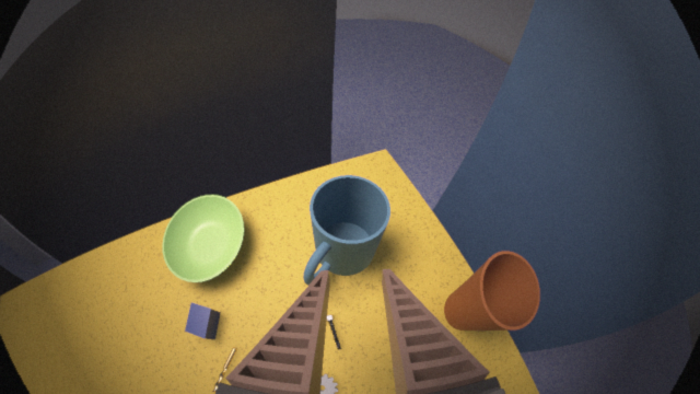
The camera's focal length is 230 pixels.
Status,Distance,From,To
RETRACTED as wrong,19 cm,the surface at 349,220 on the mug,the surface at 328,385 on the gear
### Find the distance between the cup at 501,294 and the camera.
21.6 cm

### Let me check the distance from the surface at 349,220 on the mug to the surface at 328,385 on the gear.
20.5 cm

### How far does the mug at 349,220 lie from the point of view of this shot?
30.5 cm

